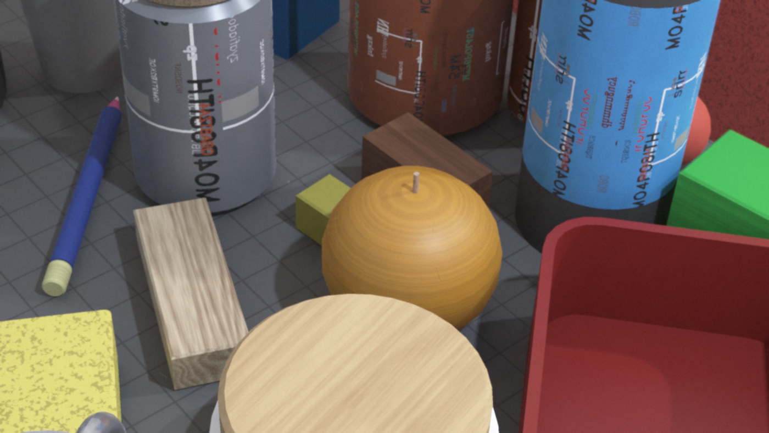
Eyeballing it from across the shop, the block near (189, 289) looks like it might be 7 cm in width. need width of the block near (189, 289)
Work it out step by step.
Distance from the camera ≈ 59.2 cm
Edge pixels: (152, 301), (232, 281)
Span in the image = sqrt((232 - 152)^2 + (301 - 281)^2) = 82 px
Focal length ≈ 1320 px
True span = distance from the camera * span in the image / focal length = 59.2 * 82 / 1320 = 3.7 cm
